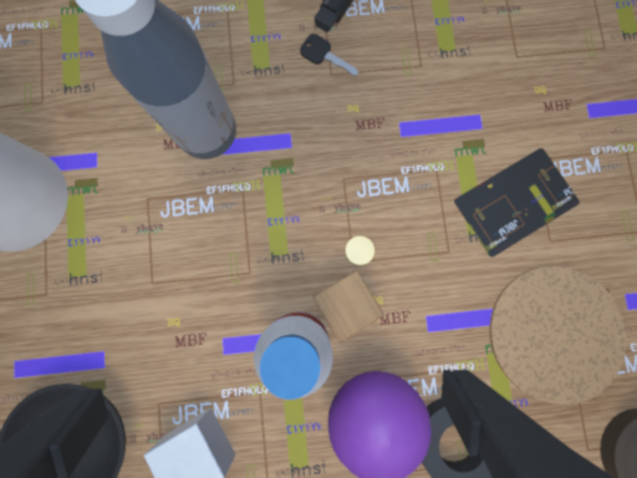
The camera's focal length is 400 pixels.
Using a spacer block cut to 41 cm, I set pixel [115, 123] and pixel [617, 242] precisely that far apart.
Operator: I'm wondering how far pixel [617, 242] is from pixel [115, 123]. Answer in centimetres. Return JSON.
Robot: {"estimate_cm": 41}
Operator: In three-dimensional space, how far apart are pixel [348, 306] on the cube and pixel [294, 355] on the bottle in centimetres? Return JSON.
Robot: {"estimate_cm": 8}
